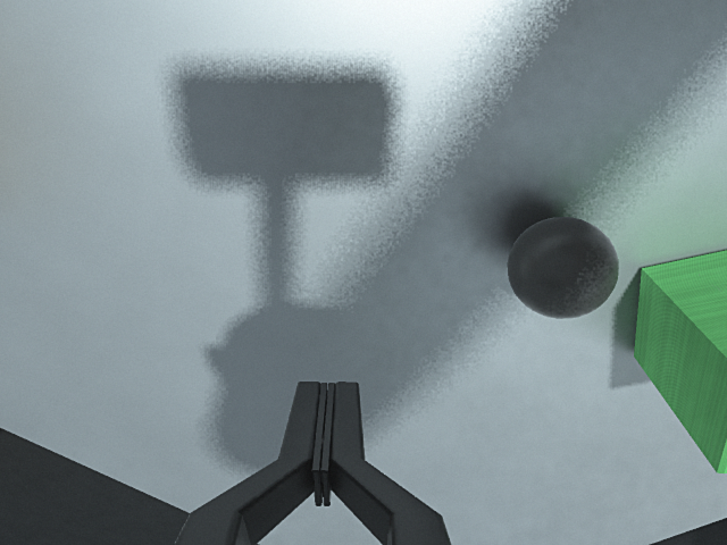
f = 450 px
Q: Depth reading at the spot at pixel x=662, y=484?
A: Roughly 29.7 cm
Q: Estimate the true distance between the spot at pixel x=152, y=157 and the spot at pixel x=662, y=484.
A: Roughly 35.7 cm
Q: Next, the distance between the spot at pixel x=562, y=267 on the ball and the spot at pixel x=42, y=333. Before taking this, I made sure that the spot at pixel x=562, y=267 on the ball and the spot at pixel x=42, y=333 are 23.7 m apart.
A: I think there's been a mix-up: it looks like 23.7 cm, not 23.7 m.
